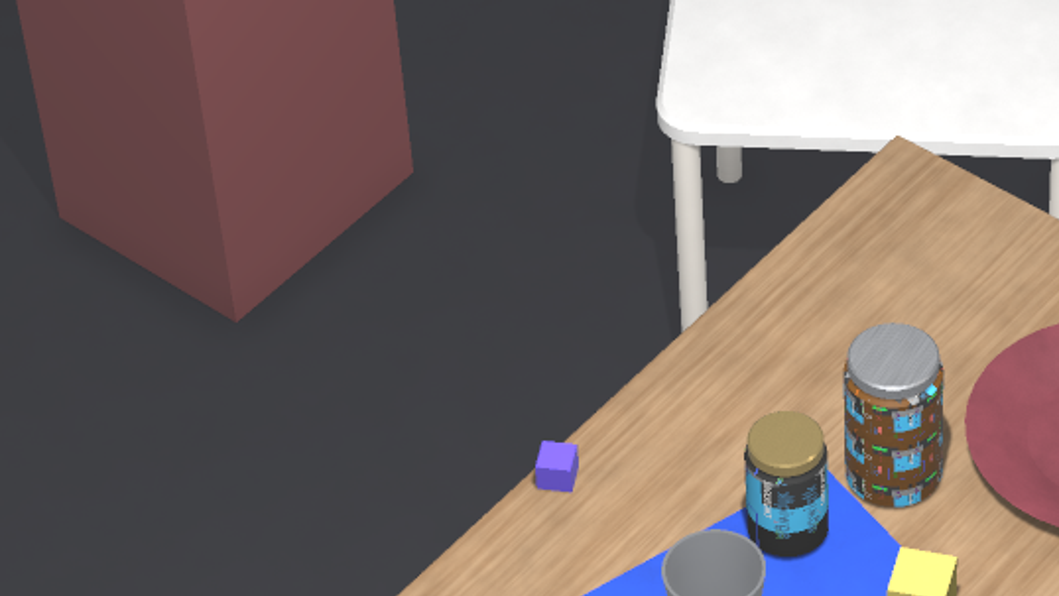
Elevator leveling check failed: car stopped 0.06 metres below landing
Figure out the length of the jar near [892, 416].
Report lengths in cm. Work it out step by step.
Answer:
Depth: about 375.3 cm
Endpoints: (893, 323), (893, 506)
Span in the image = 506 - 323 = 183 px
Focal length: about 4440 px
True span = depth * span in the image / focal length = 375.3 * 183 / 4440 = 15.5 cm
